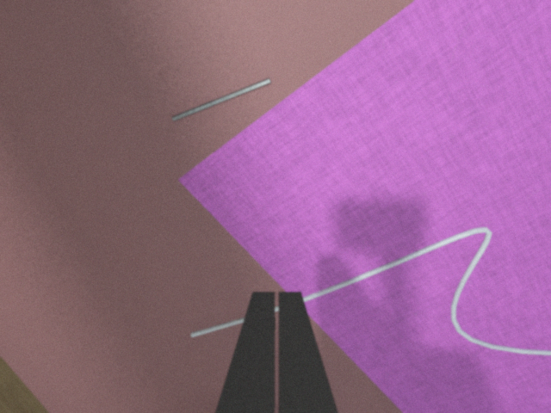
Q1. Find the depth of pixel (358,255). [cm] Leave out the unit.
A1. 30.2

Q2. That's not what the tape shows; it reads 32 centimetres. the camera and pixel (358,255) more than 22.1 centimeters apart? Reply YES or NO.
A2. YES

